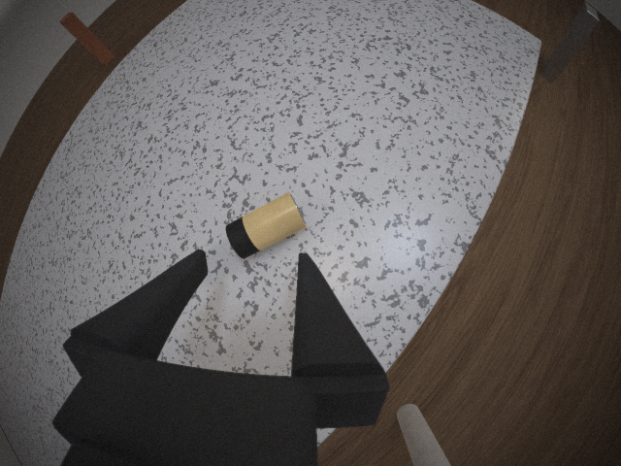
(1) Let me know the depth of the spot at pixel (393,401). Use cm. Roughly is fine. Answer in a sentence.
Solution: The camera sees the spot at pixel (393,401) at a depth of 84cm.
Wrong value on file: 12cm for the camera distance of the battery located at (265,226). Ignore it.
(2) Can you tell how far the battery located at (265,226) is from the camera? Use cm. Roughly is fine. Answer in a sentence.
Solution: In camera coordinates, the battery located at (265,226) has a depth of 21cm.
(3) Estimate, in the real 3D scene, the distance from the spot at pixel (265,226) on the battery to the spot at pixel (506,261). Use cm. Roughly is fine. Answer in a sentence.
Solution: In the real scene, the spot at pixel (265,226) on the battery and the spot at pixel (506,261) are separated by 107cm, point to point.
